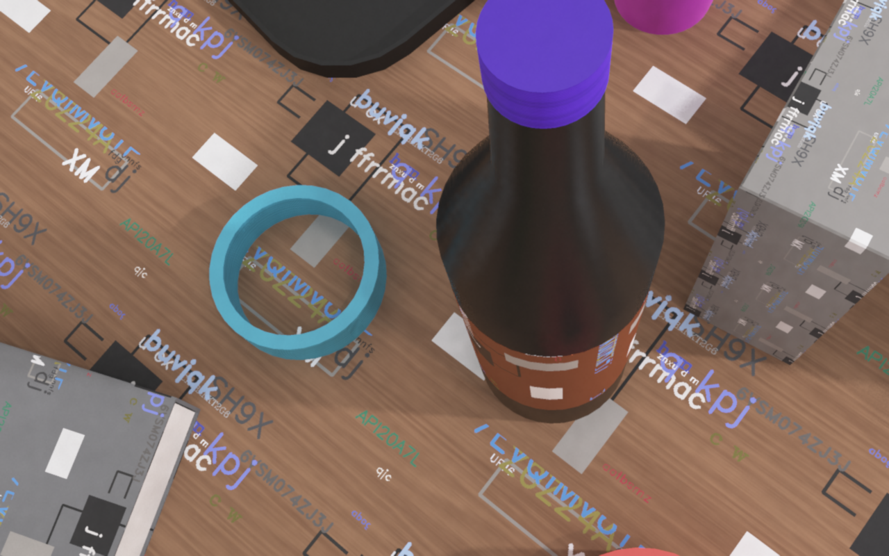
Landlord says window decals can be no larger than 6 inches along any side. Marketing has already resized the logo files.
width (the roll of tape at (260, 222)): 4 inches.
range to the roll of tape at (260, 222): 20 inches.
